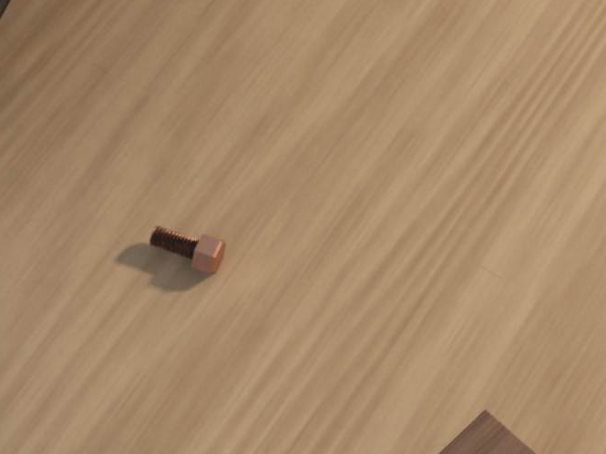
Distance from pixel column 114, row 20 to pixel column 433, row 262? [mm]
204
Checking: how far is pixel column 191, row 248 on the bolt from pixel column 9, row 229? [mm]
87
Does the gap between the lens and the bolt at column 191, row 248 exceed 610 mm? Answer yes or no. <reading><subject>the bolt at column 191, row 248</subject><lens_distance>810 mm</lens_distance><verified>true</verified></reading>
Yes
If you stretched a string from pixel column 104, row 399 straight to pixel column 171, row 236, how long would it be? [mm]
81
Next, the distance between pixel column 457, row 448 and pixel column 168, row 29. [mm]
278
